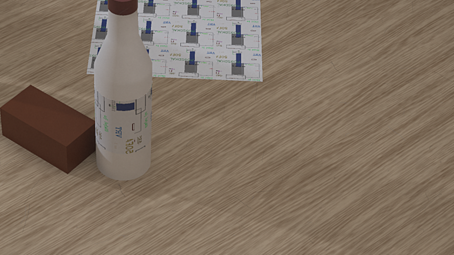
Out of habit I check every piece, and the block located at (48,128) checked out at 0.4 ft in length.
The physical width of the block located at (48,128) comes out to 0.2 ft.
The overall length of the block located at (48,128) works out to 0.4 ft.
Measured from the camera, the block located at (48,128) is 4.6 ft away.
